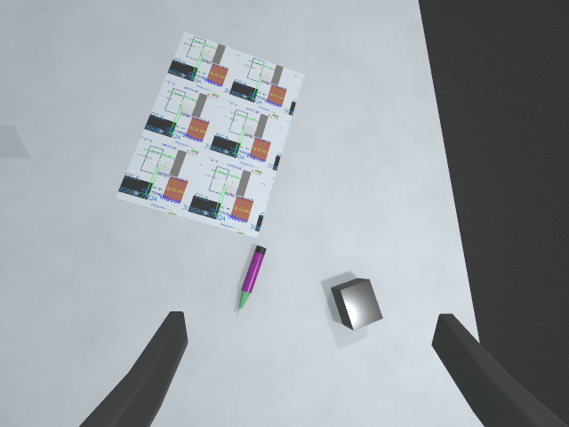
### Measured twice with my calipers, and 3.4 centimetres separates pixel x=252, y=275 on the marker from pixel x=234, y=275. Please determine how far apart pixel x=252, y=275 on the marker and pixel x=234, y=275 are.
3.4 centimetres

